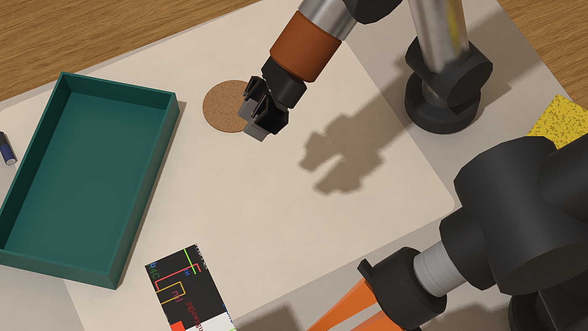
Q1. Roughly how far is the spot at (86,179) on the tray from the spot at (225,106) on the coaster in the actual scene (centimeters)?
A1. Roughly 21.8 centimetres in a straight line.

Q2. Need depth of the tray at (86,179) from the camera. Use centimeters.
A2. About 126.4 centimetres from the camera.

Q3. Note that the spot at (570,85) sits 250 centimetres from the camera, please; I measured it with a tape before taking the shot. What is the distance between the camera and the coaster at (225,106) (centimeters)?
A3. Depth: 135.2 centimetres.

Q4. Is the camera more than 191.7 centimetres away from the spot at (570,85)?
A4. yes

